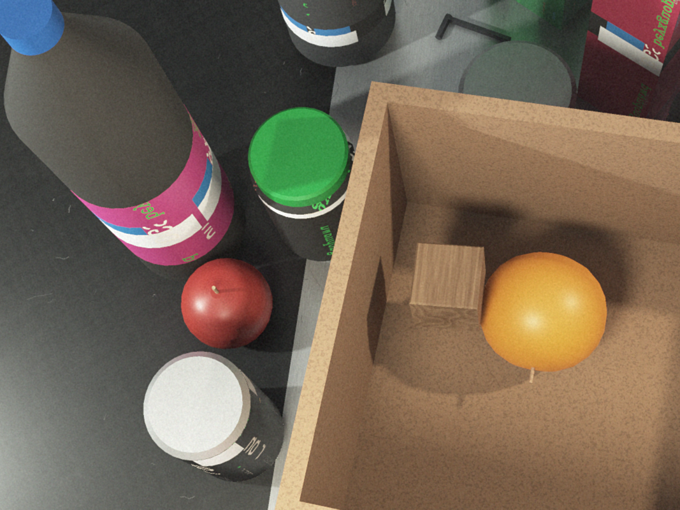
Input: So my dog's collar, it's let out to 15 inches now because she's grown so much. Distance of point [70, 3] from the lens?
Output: 35 inches
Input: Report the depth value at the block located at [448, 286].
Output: 27 inches
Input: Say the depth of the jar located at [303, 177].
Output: 27 inches
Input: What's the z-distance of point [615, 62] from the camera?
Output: 29 inches
